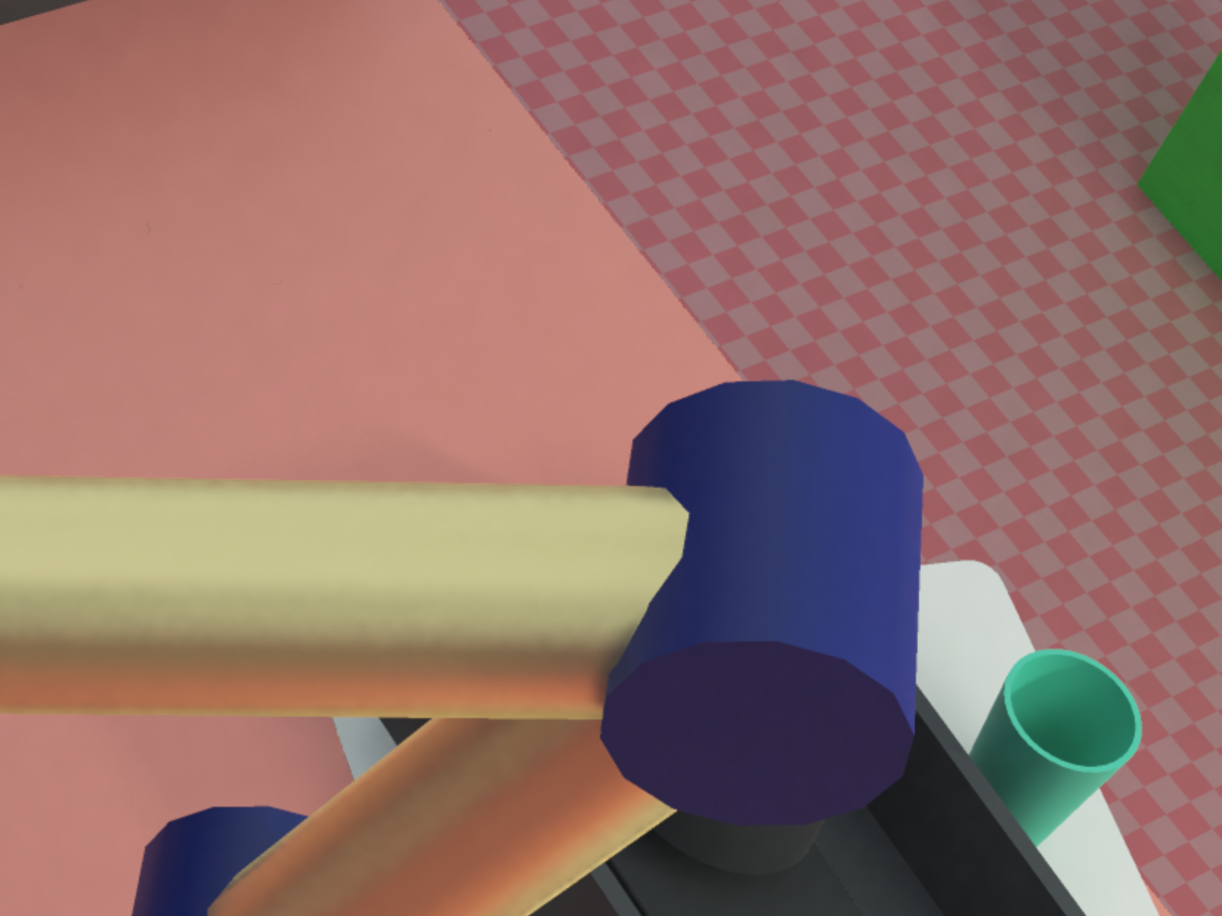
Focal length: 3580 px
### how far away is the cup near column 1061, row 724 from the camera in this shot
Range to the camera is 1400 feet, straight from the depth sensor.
1400 feet can't be right. It looks like about 5.4 feet.

